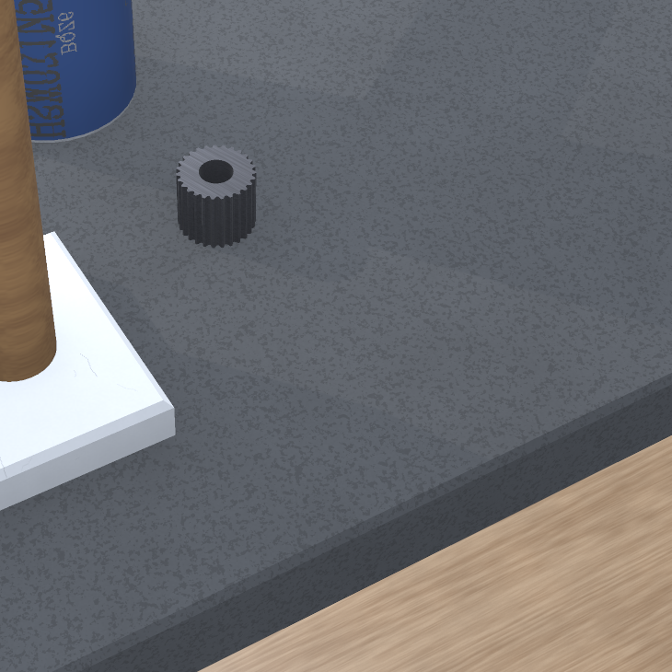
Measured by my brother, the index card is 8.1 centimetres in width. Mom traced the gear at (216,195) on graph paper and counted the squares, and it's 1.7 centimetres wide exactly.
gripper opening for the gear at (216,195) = 1.7 centimetres
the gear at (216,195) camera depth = 34.5 centimetres
